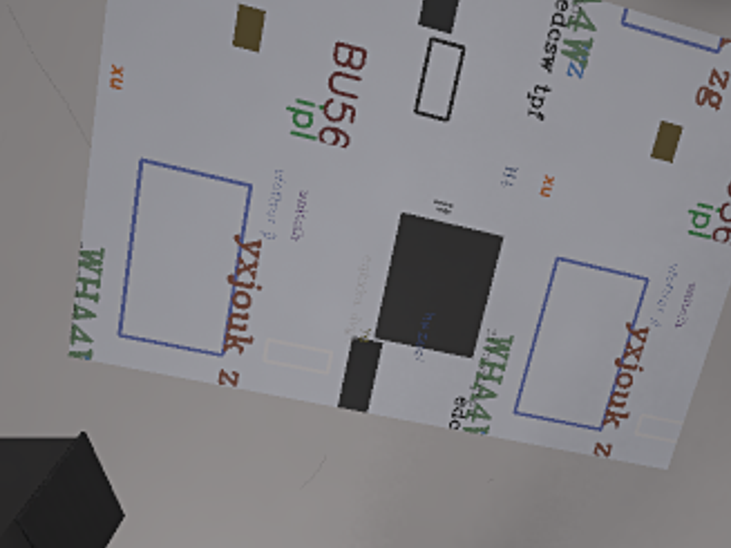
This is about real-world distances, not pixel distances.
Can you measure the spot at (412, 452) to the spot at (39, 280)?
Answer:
Around 0.186 m
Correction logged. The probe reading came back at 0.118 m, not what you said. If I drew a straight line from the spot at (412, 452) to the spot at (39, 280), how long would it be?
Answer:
0.118 m
